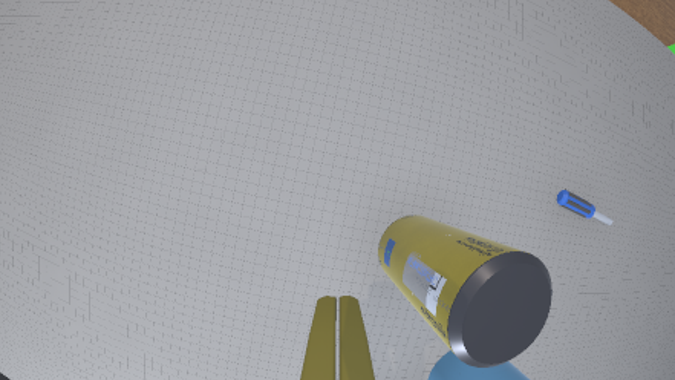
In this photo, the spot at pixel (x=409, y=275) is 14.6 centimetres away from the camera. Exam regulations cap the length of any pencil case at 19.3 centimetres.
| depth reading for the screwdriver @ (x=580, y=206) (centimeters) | 21.5 |
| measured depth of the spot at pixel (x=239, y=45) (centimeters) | 19.6 |
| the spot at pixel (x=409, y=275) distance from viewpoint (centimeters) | 14.6 |
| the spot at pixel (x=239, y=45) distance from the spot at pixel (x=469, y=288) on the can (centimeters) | 19.1 |
